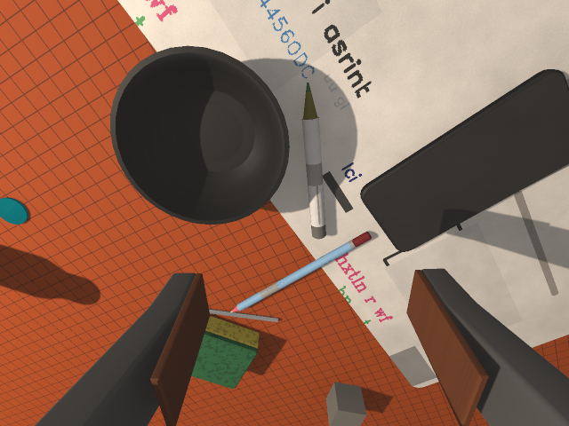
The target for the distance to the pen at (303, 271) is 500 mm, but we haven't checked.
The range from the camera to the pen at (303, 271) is 264 mm.
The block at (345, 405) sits 321 mm from the camera.
